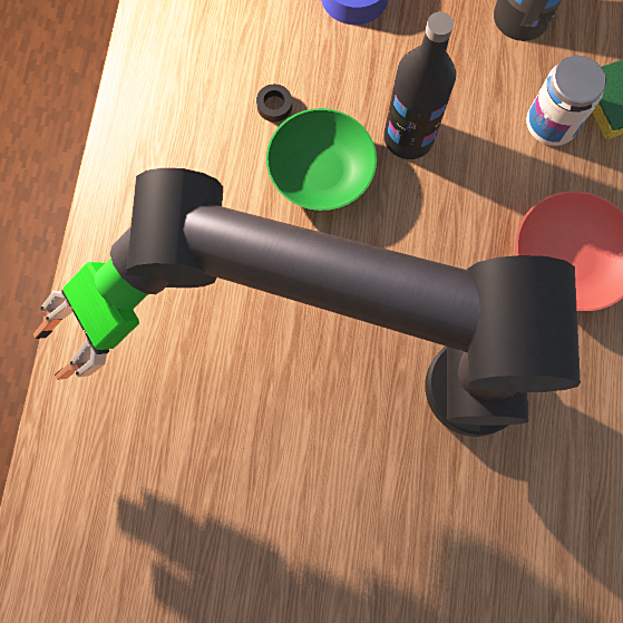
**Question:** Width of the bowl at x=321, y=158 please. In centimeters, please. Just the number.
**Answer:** 15.7

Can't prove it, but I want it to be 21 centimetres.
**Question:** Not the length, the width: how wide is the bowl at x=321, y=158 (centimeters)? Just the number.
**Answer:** 15.7

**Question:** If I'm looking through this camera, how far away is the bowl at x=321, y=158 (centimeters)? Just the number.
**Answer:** 125.8

